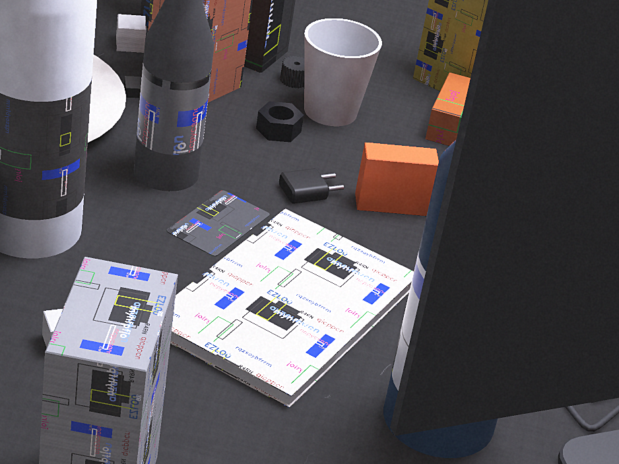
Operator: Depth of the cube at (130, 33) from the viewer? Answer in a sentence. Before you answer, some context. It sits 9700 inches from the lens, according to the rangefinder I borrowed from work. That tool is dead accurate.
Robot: About 63.4 inches, going by the photo. Is 9700 inches a typo?
